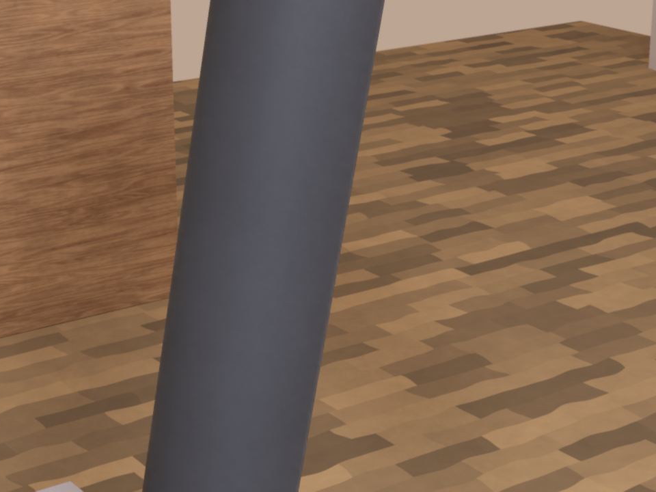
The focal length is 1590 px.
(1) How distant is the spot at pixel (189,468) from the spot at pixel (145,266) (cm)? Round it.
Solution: ~282 cm
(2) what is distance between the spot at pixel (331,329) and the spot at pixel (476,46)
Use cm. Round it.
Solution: ~300 cm
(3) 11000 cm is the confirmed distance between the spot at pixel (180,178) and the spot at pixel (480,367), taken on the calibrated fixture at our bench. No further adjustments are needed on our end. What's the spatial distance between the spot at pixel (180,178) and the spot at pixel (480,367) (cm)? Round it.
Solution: 11000 cm can't be right. It looks like about 151 cm.
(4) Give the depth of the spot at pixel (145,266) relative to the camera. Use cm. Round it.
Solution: ~346 cm
